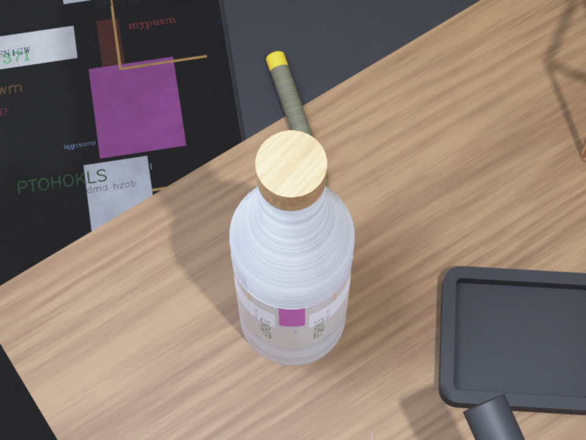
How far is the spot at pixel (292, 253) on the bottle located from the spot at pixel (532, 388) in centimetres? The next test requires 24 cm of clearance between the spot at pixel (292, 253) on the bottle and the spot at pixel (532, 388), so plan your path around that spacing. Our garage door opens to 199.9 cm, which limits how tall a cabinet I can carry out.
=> 21.3
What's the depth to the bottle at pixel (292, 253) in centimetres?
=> 67.2
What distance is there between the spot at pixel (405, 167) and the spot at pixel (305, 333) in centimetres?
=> 14.8
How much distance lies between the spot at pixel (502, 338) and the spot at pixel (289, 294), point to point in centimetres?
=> 18.1
